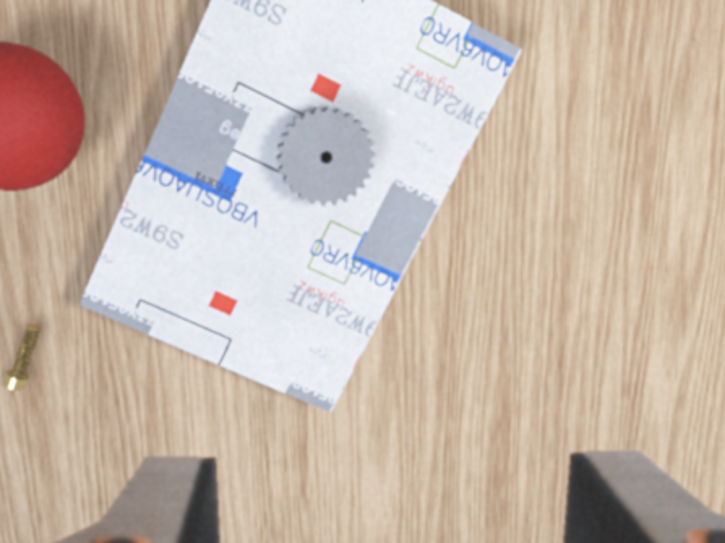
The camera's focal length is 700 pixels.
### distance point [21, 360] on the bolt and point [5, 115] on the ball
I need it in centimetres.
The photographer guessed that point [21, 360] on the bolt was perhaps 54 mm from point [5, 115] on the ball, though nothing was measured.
15.2 cm.

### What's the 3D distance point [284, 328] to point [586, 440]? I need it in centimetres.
20.9 cm.

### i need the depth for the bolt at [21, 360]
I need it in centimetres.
38.1 cm.

